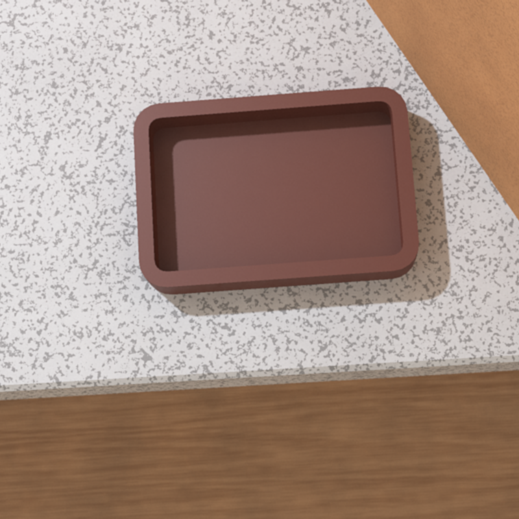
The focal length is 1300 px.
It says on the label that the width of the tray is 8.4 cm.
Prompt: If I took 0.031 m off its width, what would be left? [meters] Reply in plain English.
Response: Going by the figure you gave, it's 0.053 m.

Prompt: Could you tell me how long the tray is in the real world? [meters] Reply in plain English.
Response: 0.119 m.

